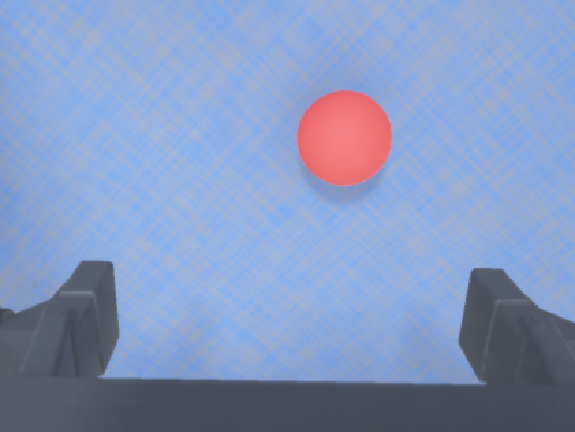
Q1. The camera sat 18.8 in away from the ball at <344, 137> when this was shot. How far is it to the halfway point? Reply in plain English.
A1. That comes to 9.4 in.

